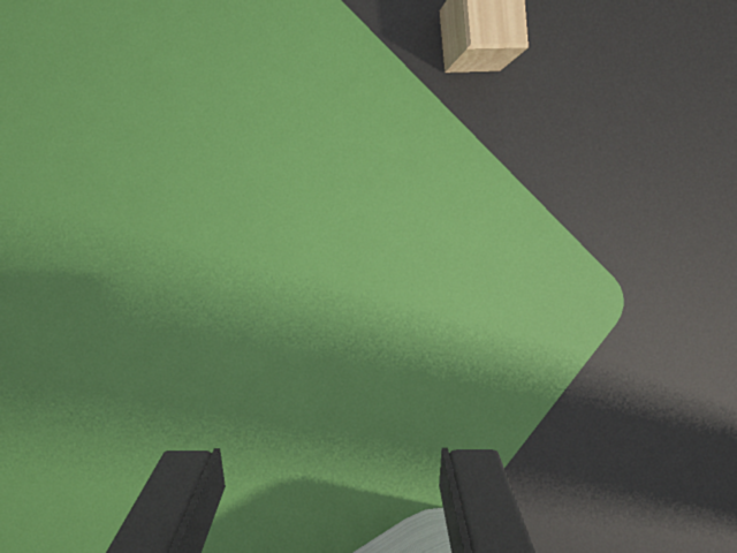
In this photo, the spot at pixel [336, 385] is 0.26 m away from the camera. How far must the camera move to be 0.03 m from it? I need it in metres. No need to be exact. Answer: 0.23
